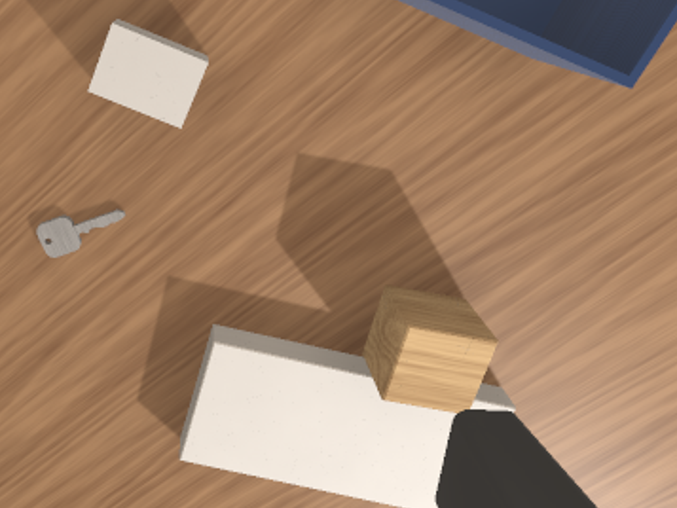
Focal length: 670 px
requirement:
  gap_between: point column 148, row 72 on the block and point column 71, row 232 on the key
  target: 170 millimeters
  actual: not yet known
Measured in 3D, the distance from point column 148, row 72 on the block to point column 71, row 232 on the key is 107 millimeters.
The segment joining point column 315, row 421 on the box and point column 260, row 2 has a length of 243 millimeters.
